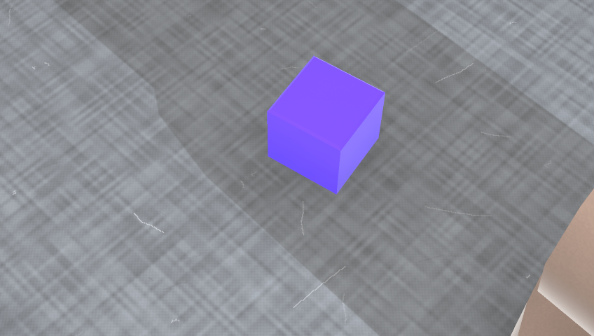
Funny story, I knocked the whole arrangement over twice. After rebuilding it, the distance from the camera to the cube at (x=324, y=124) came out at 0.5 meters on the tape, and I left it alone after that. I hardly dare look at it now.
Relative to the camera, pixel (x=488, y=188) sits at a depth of 0.533 meters.
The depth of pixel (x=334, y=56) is 0.582 meters.
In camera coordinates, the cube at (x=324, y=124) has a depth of 0.5 meters.
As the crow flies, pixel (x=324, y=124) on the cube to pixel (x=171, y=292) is 0.115 meters.
